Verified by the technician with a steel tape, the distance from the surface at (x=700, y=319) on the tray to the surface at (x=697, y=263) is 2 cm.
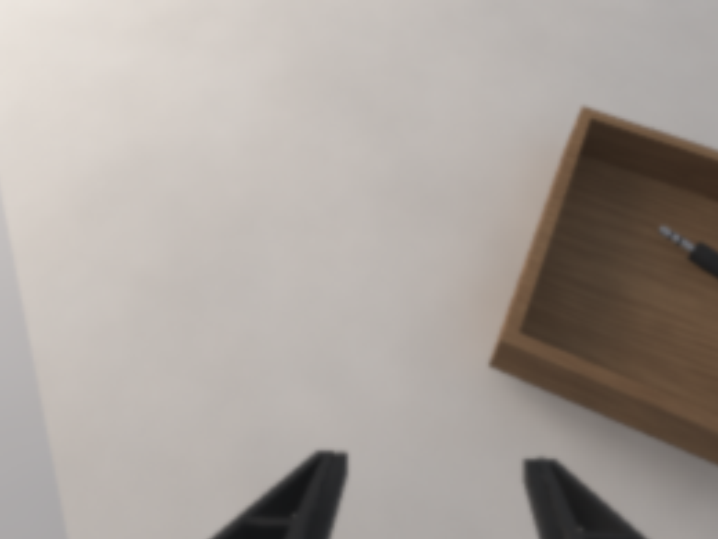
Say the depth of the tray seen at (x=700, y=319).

22.7 cm.

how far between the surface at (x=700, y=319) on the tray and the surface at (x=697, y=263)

2 cm.

